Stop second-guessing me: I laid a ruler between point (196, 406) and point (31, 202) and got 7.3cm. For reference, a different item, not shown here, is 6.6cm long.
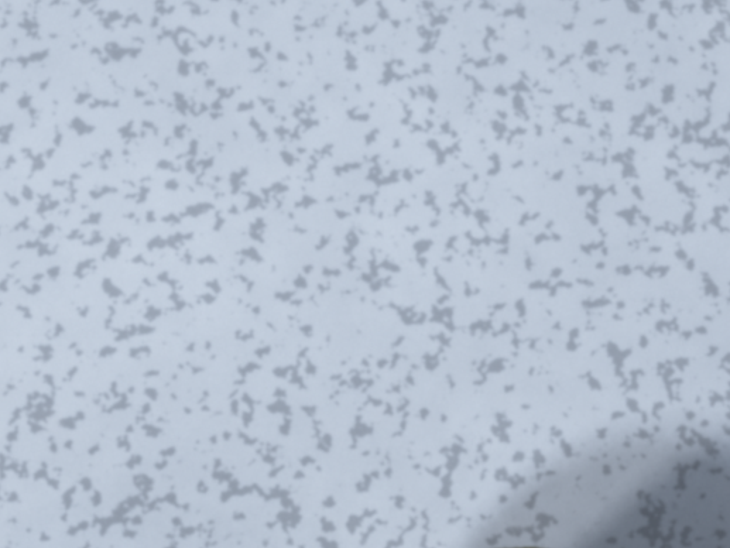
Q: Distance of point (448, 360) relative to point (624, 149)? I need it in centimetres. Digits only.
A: 7.7
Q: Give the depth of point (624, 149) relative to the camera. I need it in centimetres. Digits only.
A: 75.4
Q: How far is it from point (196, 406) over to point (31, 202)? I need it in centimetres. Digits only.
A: 7.3
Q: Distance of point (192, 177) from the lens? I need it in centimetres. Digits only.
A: 75.5
